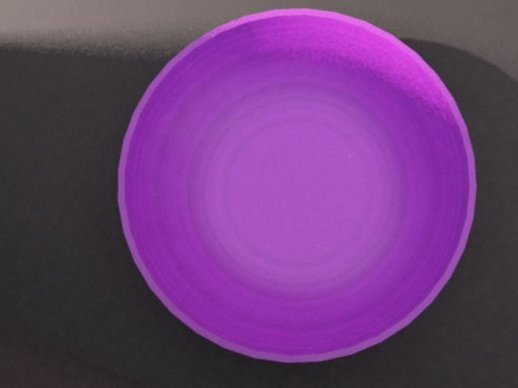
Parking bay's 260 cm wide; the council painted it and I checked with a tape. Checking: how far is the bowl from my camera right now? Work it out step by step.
True size ≈ 16.1 cm
Edges: (118, 185), (476, 185)
Size in pixels = 476 − 118 = 358 px
Focal length ≈ 830 px
Distance = focal length × true size / size in pixels = 830 × 16.1 / 358 = 37.3 cm
